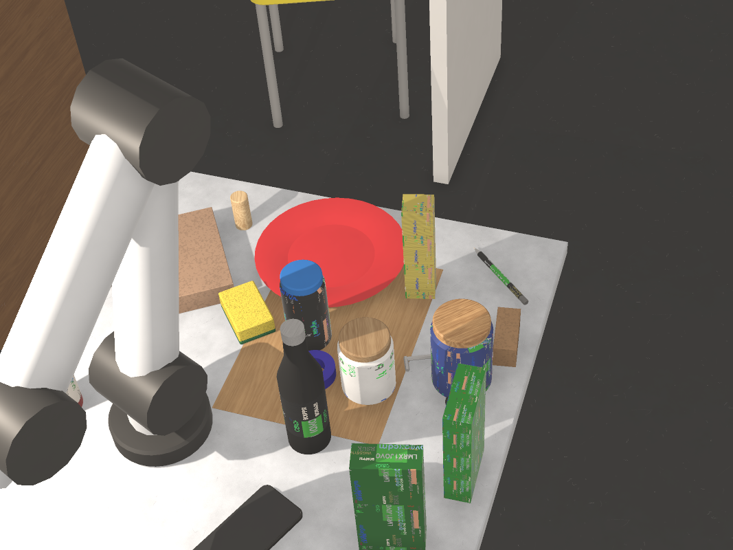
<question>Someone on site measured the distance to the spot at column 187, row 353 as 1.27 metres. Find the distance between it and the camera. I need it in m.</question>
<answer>1.27 metres</answer>
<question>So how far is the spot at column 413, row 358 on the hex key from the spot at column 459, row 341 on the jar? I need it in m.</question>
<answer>around 0.12 metres</answer>
